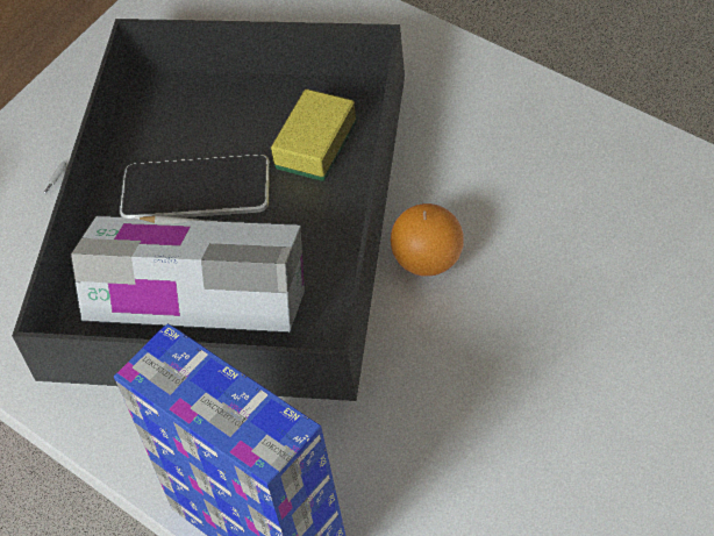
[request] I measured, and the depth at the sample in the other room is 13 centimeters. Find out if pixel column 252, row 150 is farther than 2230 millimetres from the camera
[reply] No
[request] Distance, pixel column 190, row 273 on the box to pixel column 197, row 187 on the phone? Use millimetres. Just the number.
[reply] 176
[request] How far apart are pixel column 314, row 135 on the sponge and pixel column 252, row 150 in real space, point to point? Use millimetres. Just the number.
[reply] 77
